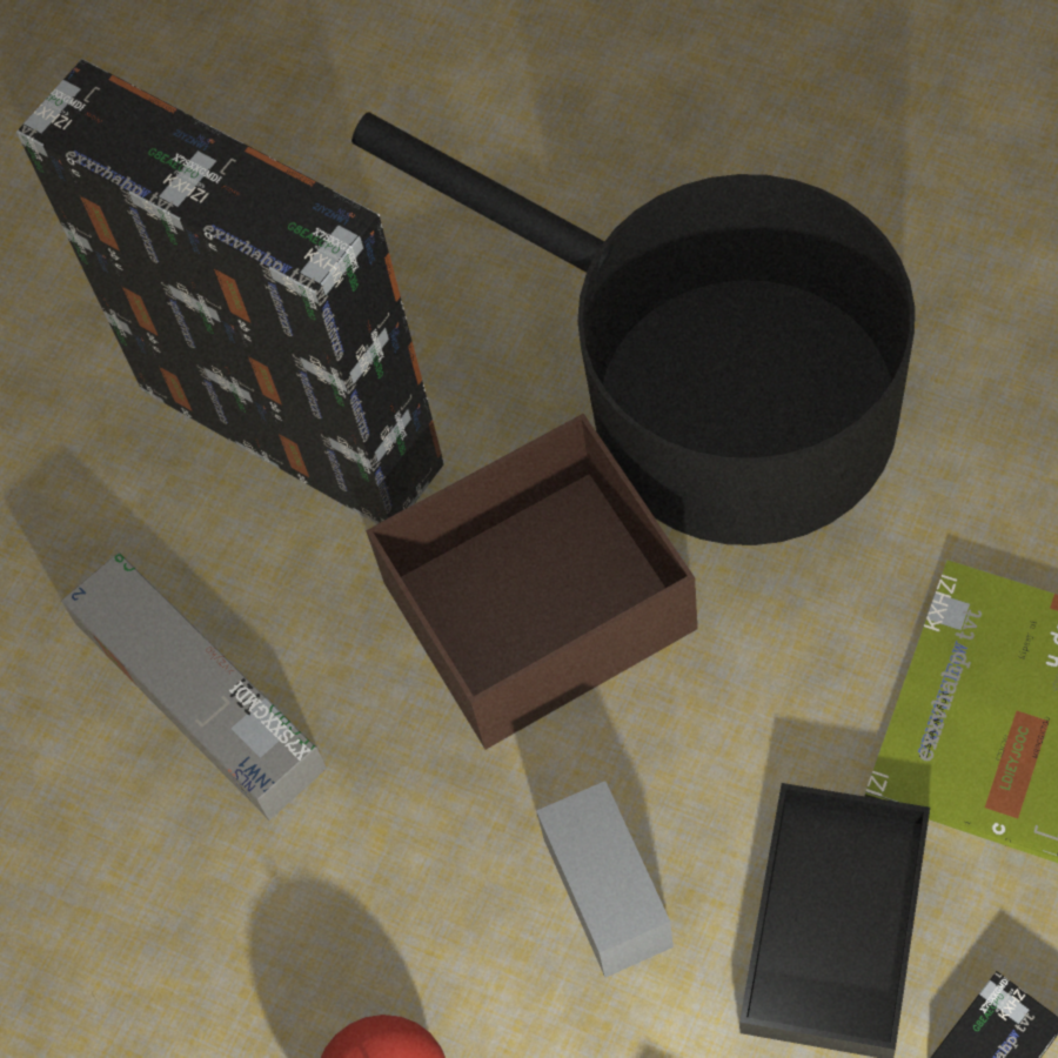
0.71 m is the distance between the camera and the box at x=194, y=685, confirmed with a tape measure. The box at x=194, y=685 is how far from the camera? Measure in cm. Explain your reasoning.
Distance from the camera ~ 71.0 cm (as stated)
So the depth is 71.0 cm.
